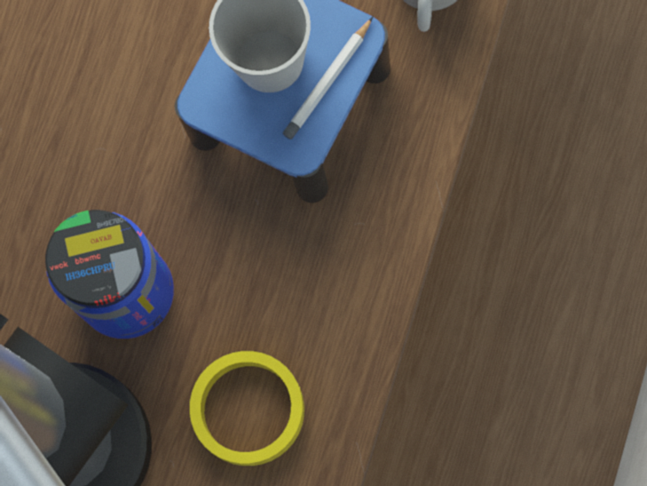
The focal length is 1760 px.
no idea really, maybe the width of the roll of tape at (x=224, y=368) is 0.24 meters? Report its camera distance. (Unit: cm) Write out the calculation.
Actual span ≈ 9.6 cm
Endpoints: (206, 367), (287, 448)
Span in pixels = √((287 − 206)² + (448 − 367)²) = 115 px
Depth = focal length × actual span / span in pixels = 1760 × 9.6 / 115 = 146.9 cm
